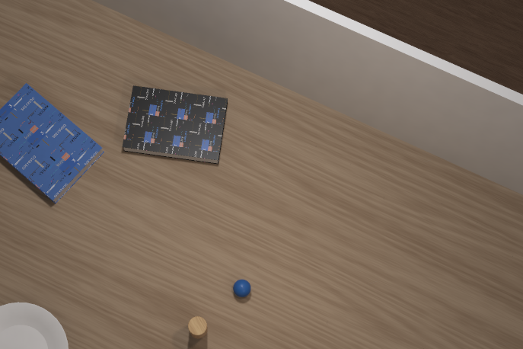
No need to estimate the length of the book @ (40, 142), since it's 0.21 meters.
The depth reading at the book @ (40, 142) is 1.56 meters.
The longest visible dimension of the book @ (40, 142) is 0.21 meters.
